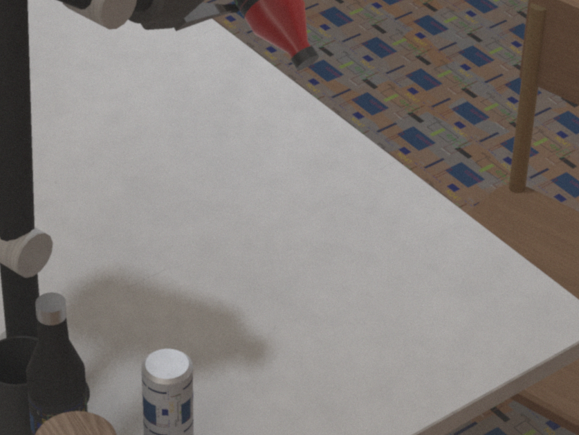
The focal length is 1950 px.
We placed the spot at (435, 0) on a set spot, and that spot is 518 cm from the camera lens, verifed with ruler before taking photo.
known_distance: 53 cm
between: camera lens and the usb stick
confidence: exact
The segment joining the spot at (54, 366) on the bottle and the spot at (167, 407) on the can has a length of 15 cm.
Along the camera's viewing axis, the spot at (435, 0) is 518 cm out.
